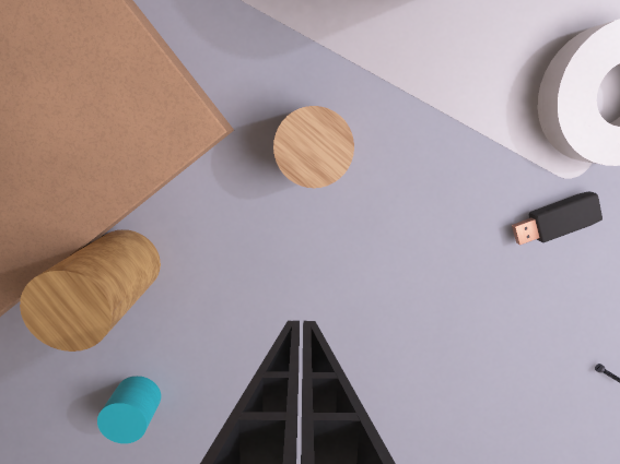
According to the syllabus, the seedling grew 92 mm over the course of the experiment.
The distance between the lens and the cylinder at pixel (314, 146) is 204 mm.
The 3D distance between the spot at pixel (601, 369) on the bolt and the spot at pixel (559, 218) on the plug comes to 112 mm.
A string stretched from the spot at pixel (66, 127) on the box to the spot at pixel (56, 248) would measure 63 mm.
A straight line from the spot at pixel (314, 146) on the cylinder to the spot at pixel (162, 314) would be 142 mm long.
